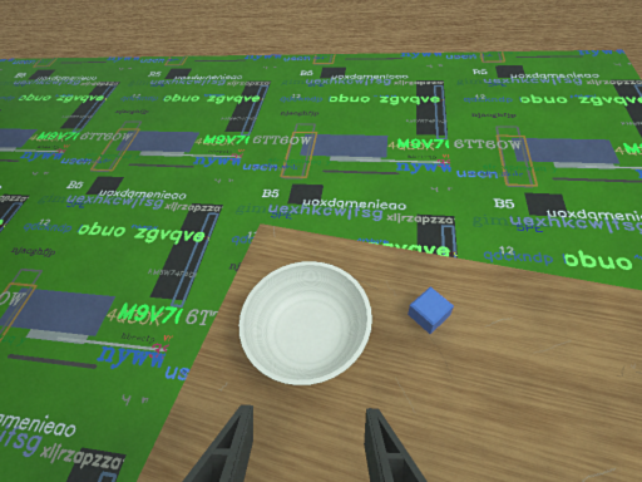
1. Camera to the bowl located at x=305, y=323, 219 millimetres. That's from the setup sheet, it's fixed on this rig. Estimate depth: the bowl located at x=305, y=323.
219 millimetres.
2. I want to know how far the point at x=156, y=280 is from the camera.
Roughly 250 millimetres.
